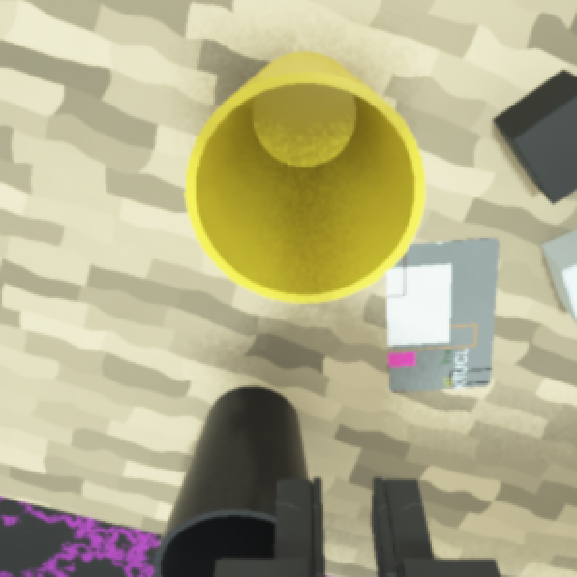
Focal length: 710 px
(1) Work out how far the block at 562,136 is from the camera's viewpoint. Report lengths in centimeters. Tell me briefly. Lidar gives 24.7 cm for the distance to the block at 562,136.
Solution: According to the information above, 24.7 cm.
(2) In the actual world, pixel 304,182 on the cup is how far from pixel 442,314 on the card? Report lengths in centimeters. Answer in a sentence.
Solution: I get 9.2 cm.
